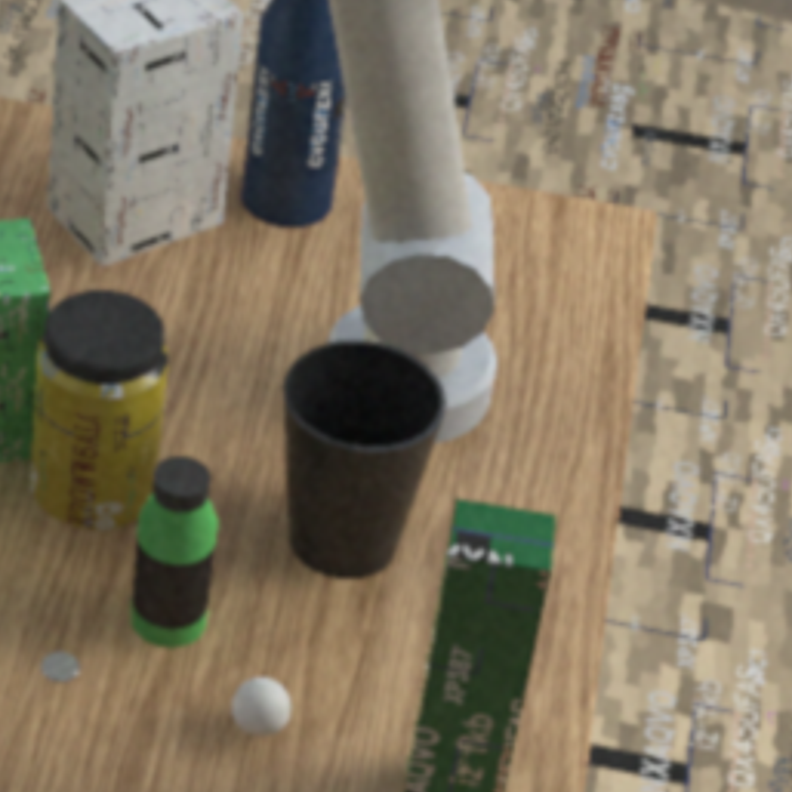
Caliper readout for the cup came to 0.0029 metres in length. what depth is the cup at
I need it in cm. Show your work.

0.0029 metres can't be right, so I'll go by the picture.
Physical size ≈ 13.3 cm
Opposite edges: (365, 340), (365, 577)
Size in pixels = 577 - 340 = 237 px
Focal length ≈ 2980 px
Depth = focal length · physical size / size in pixels = 2980 · 13.3 / 237 = 167.2 cm
